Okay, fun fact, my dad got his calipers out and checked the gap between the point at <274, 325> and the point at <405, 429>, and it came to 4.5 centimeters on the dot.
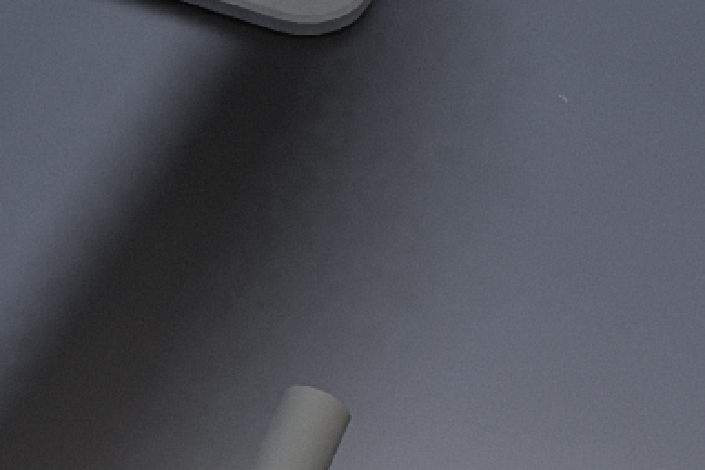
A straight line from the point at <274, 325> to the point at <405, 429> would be 4.5 centimeters long.
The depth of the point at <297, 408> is 63.5 centimeters.
